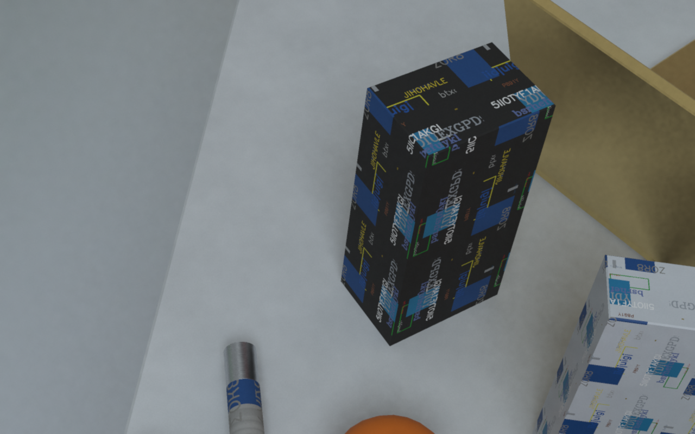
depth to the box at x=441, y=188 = 65.5 cm
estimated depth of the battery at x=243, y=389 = 70.6 cm
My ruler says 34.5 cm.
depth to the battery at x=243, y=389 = 34.5 cm
